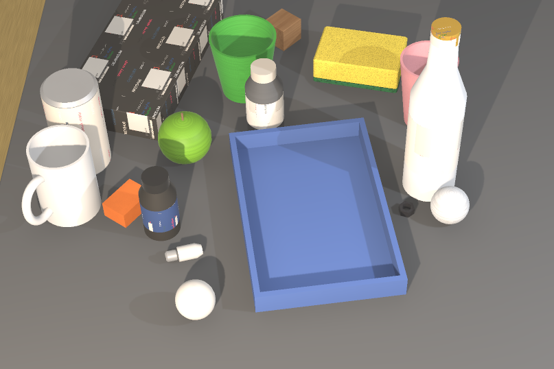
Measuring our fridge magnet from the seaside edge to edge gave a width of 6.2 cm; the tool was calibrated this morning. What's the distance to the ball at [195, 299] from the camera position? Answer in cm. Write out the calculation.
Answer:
Real size ≈ 4.2 cm
Edges: (175, 299), (215, 299)
Apparent size = 215 − 175 = 40 px
Focal length ≈ 1140 px
Depth = focal length × real size / apparent size = 1140 × 4.2 / 40 = 119.7 cm
